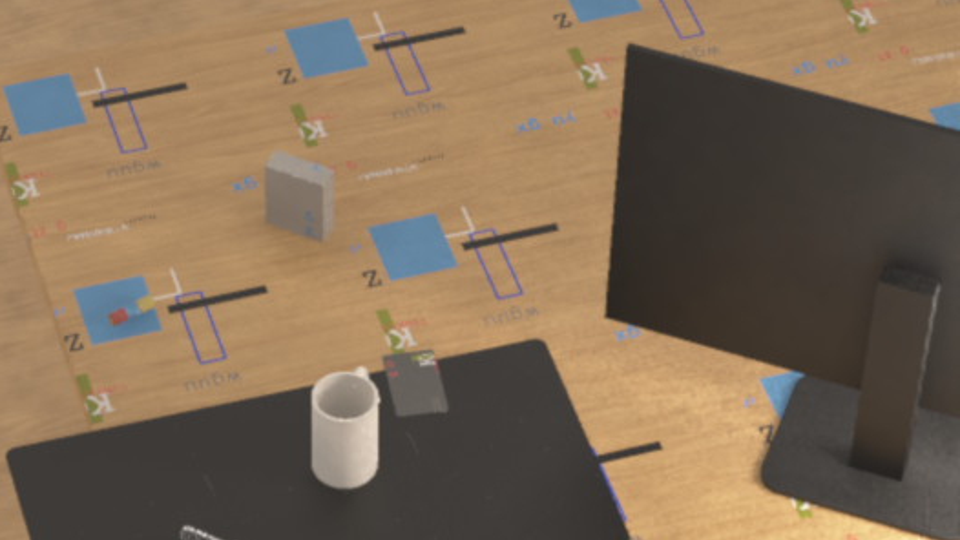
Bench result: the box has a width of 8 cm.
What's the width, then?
No need to estimate: it's 8 cm.

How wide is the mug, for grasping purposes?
6 cm wide.

